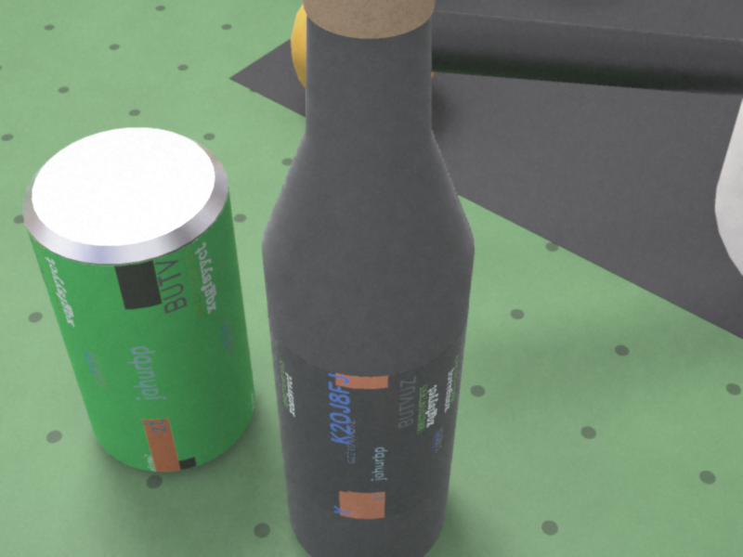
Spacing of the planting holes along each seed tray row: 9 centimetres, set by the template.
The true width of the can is 6 centimetres.
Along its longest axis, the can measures 13 centimetres.
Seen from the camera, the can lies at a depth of 32 centimetres.
